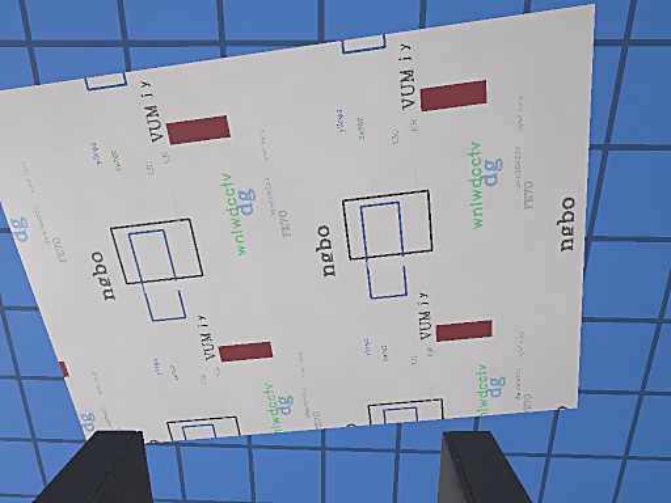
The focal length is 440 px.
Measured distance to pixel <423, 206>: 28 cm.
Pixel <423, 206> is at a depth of 28 cm.
